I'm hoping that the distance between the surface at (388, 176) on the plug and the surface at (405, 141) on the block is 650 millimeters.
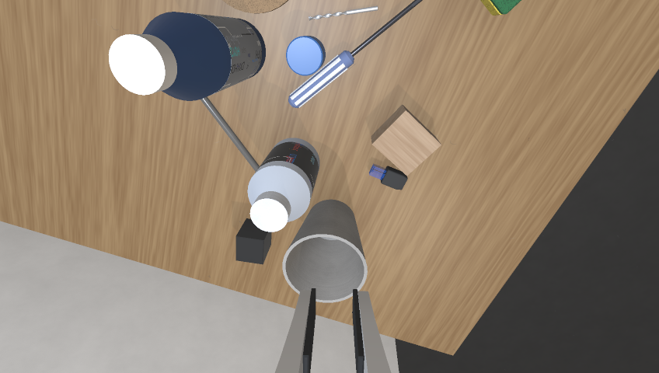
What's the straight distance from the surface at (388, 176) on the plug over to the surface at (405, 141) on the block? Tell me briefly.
The distance is about 47 millimeters.

